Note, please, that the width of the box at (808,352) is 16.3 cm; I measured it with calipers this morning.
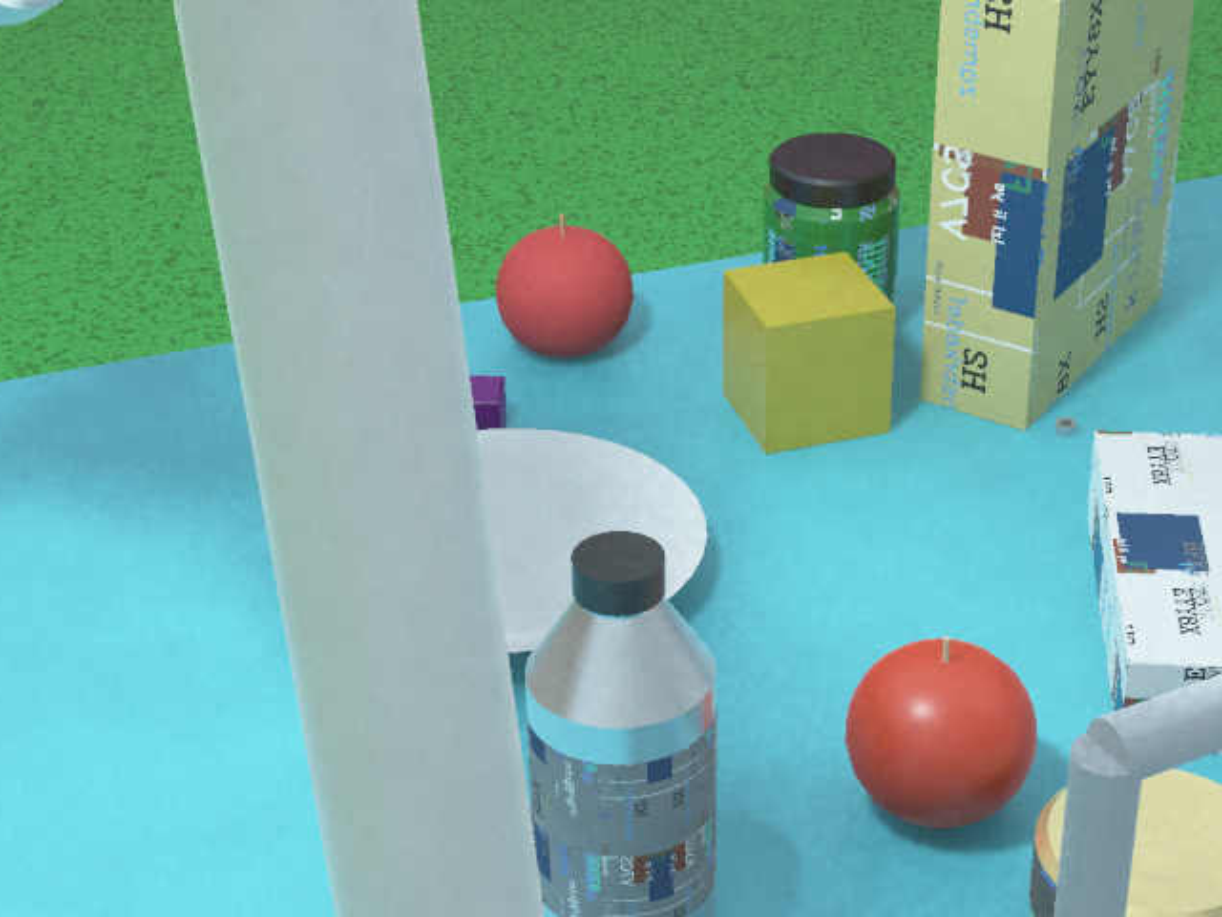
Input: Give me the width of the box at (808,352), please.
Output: 16.3 cm wide.
